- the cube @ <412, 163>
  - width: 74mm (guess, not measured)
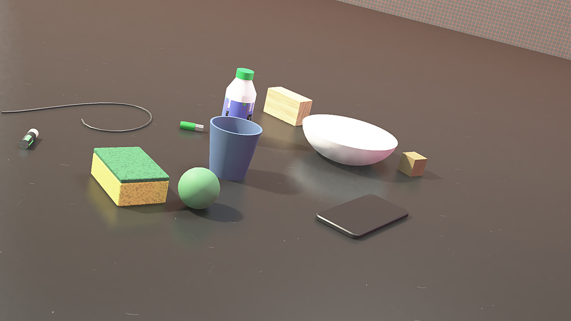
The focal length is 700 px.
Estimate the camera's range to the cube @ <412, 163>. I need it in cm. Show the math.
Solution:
Physical size ≈ 4.6 cm
Edge pixels: (399, 160), (424, 167)
Size in the image = √((424 − 399)² + (167 − 160)²) = 26 px
Depth = focal length × physical size / size in the image = 700 × 4.6 / 26 = 123.8 cm
